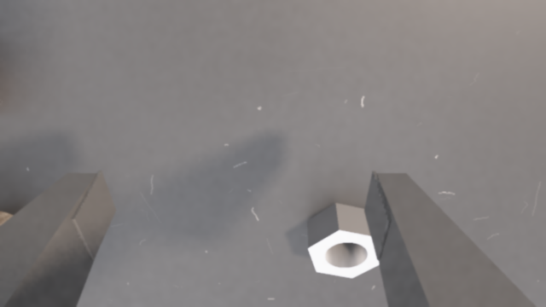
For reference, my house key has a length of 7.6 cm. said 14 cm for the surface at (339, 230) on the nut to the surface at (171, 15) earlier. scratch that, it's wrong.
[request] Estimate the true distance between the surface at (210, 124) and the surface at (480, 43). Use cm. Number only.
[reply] 10.3
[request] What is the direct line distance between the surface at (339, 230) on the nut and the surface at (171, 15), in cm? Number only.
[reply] 10.9
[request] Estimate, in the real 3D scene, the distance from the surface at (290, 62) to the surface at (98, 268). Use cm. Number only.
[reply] 16.9
